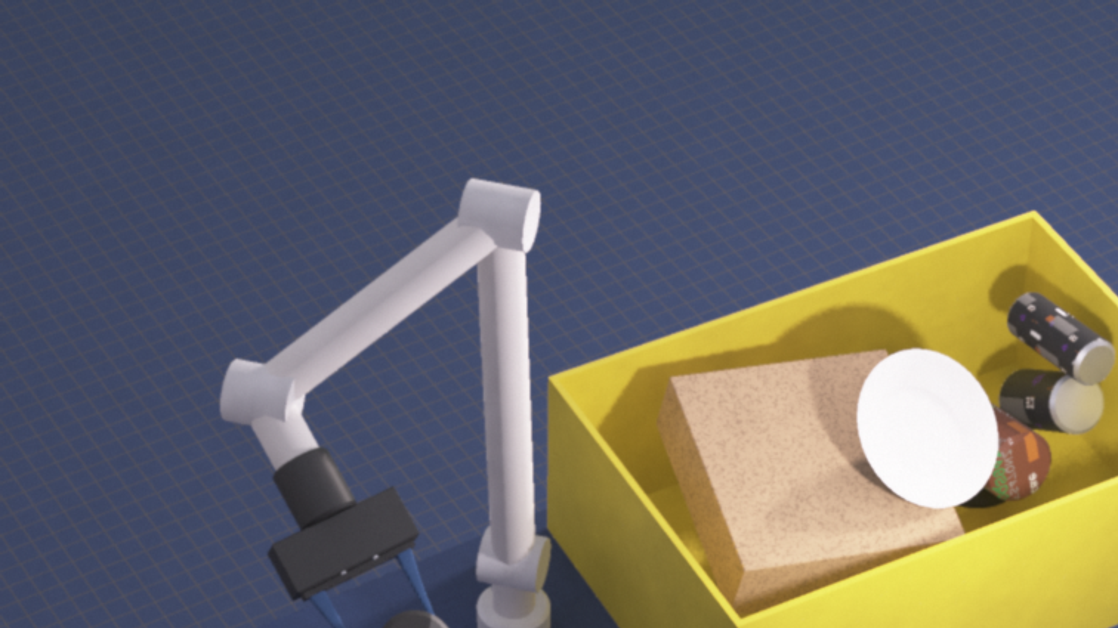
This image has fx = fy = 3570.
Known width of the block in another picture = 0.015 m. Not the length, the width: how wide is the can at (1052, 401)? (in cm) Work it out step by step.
Depth ≈ 381.1 cm
Opposite edges: (1048, 431), (1054, 371)
Apparent size = √((1054 − 1048)² + (431 − 371)²) = 60 px
Actual size = depth × apparent size ÷ focal length = 381.1 × 60 ÷ 3570 = 6.4 cm
